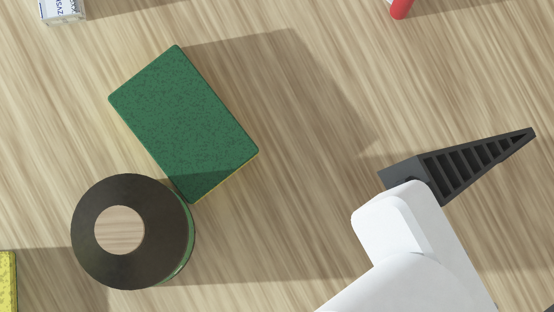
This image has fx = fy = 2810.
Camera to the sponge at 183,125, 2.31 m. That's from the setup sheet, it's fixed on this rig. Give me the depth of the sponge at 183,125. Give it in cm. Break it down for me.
Distance from the camera: about 231.0 cm (as stated)
So the depth is 231.0 cm.
